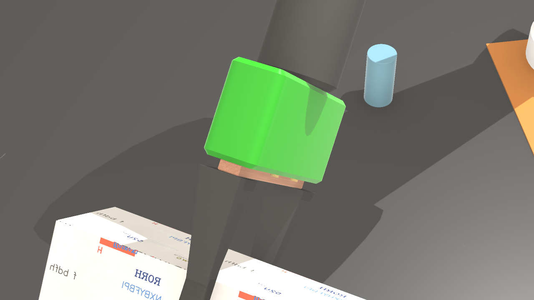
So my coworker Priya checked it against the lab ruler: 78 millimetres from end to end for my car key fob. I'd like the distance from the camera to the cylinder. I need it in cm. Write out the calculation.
Physical size ≈ 5.8 cm
Endpoints: (377, 107), (383, 44)
Apparent size = √((383 − 377)² + (107 − 44)²) = 63 px
Focal length ≈ 1060 px
Depth = focal length × physical size / apparent size = 1060 × 5.8 / 63 = 97.6 cm
